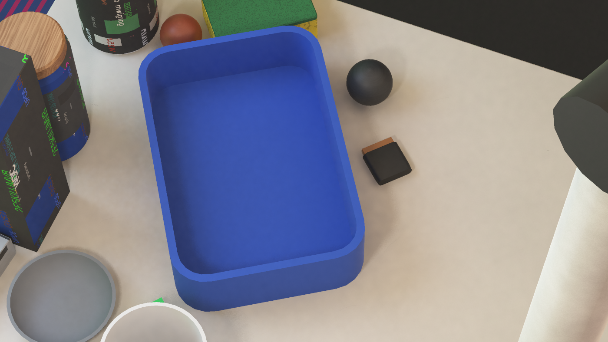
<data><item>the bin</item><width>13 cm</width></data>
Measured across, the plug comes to 3 cm.
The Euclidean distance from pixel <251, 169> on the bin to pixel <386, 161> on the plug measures 10 cm.
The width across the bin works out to 13 cm.
